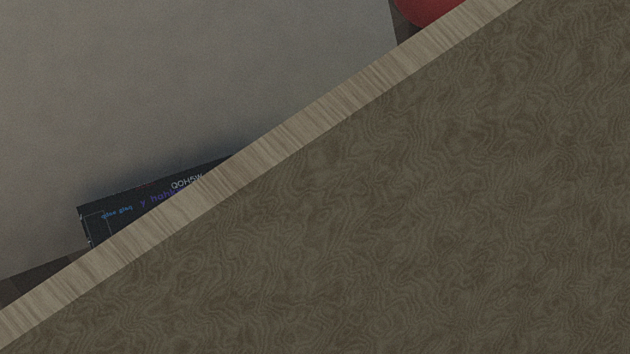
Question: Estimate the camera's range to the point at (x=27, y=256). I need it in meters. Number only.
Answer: 2.57

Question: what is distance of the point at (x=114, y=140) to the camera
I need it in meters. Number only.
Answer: 2.51

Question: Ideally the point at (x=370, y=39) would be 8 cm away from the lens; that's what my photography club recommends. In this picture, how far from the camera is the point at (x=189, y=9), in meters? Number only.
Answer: 2.44

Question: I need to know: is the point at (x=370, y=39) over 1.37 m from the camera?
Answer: yes

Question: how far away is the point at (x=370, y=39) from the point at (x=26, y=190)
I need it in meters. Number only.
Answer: 0.25

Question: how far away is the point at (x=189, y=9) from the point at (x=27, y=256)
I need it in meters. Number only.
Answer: 0.24

